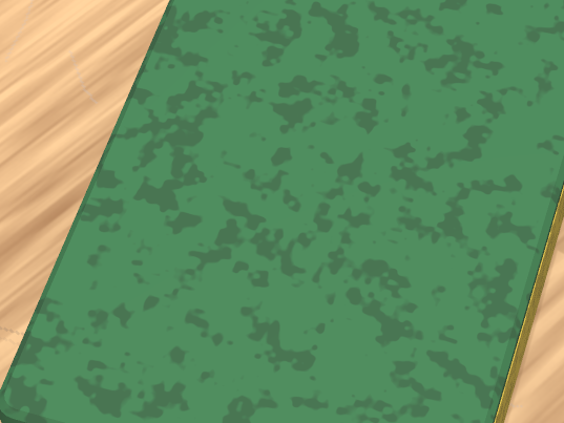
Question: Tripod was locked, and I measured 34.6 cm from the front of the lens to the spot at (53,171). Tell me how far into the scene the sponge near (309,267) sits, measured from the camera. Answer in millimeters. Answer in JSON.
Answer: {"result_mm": 299}

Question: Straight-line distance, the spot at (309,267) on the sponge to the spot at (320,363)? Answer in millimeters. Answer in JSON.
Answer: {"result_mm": 14}

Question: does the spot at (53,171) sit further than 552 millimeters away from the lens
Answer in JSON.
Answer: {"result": false}

